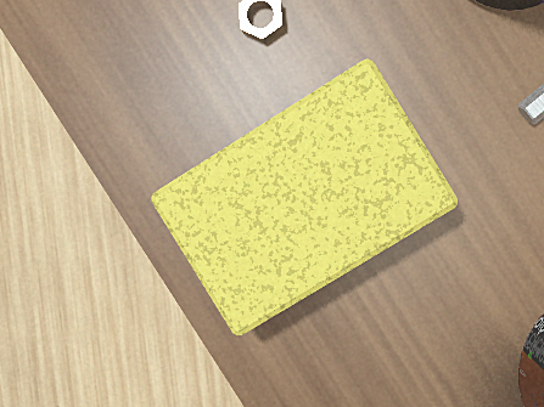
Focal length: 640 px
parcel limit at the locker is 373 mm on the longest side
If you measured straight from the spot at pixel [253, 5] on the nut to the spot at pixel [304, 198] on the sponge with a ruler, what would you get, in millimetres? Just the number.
81
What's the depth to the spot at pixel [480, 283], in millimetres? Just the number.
245
